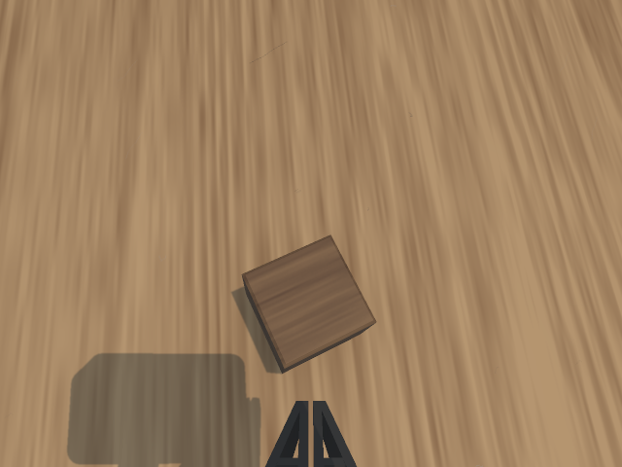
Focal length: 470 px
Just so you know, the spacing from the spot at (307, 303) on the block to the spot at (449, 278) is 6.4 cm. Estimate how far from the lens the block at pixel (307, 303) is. 13.6 cm
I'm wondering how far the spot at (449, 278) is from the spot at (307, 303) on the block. 6.4 cm
